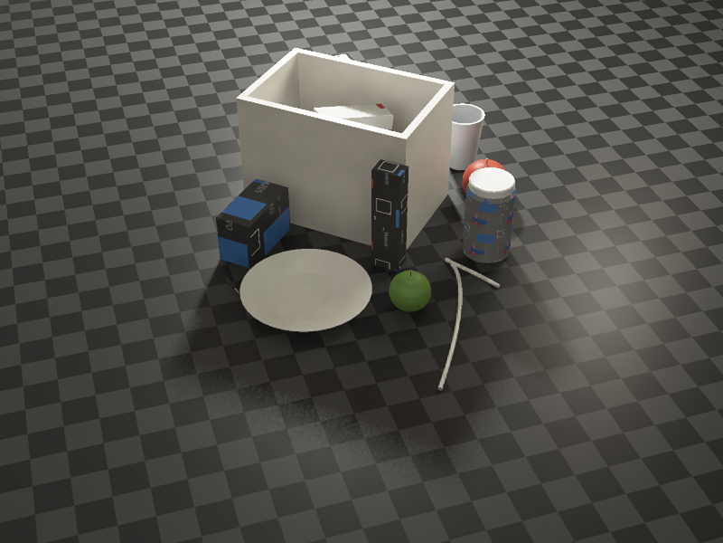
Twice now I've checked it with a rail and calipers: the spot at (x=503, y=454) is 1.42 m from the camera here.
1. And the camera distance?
1.42 m.
